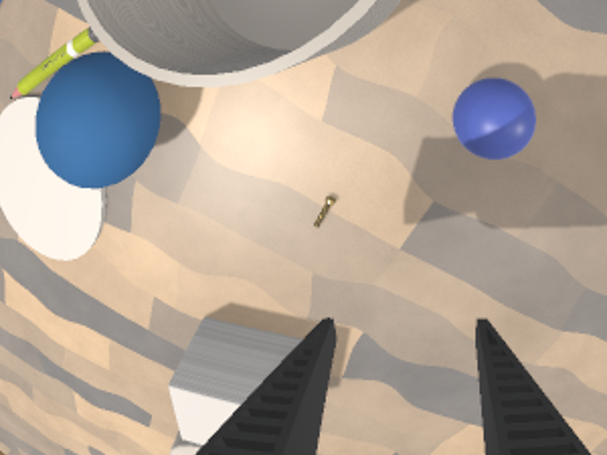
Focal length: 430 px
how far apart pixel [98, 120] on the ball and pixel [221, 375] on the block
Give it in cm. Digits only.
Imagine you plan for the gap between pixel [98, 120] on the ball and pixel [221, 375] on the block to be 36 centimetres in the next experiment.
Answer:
13.1
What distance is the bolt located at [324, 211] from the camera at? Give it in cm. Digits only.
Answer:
19.5
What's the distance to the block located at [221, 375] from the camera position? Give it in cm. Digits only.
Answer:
20.8
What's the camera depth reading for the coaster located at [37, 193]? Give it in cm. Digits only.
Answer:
22.8
